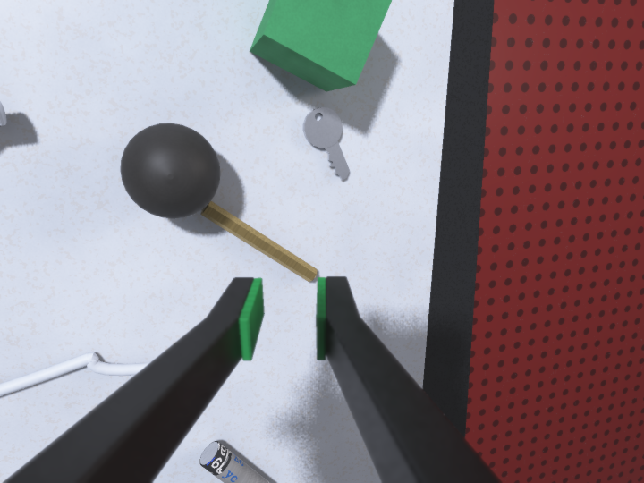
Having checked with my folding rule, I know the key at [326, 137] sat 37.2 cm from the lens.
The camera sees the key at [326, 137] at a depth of 37.2 cm.
